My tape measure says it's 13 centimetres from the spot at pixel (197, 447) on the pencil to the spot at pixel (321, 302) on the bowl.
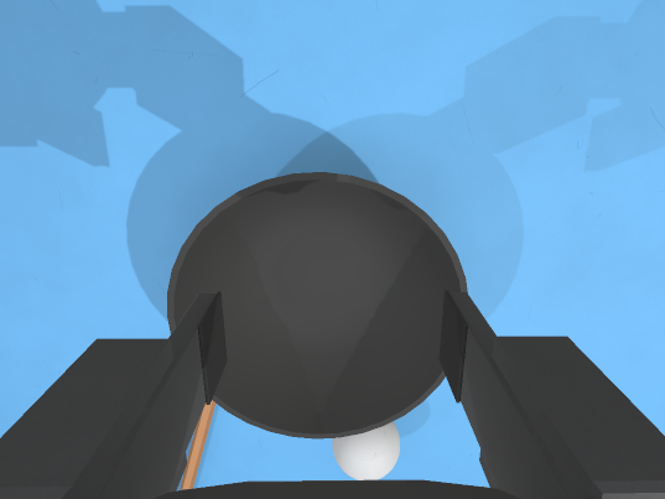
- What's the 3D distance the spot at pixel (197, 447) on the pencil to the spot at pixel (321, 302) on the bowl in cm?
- 13 centimetres
